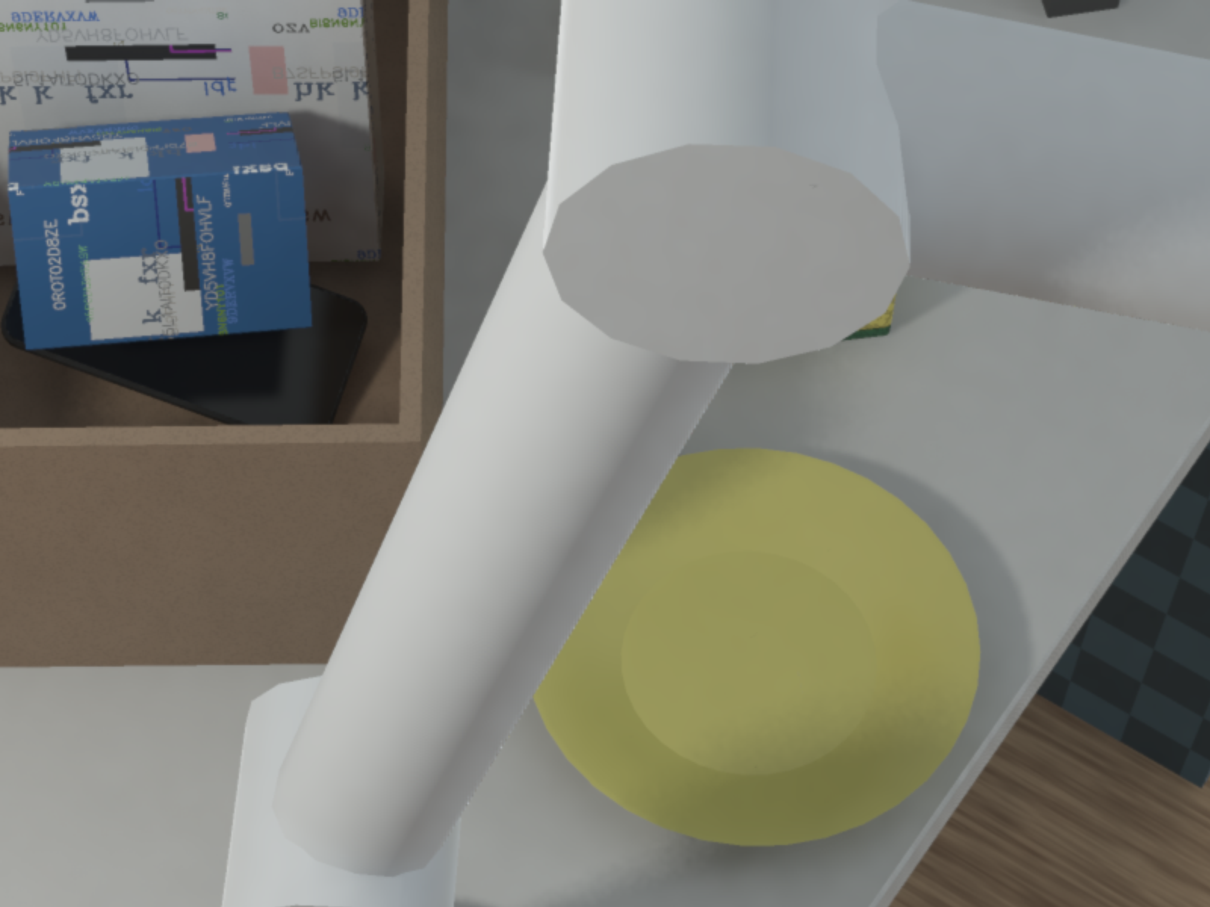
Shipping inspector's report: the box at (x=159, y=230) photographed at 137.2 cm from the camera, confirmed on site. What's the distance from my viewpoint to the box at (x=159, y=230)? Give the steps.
Depth ≈ 137.2 cm, as given
So the depth is 137.2 cm.
